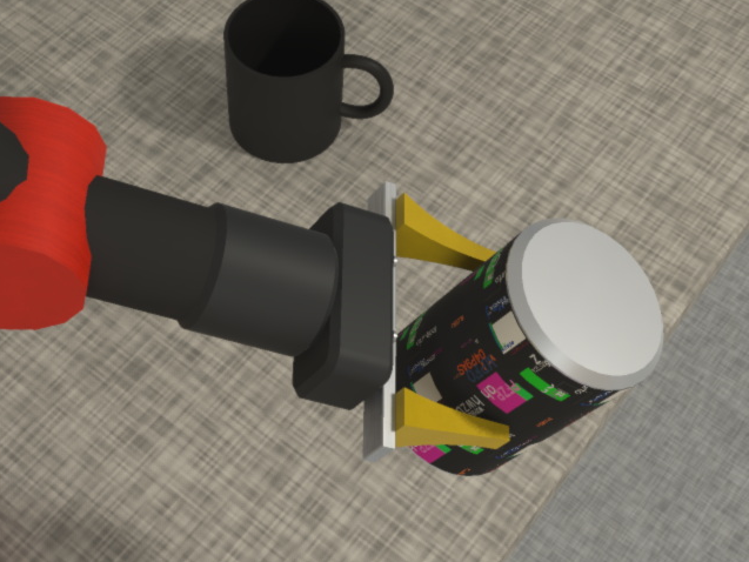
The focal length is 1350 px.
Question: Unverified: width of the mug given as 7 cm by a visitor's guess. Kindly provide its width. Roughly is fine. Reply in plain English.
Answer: 10 cm, roughly.

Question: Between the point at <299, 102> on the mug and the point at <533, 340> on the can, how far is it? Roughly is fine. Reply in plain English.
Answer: The distance is about 43 cm.

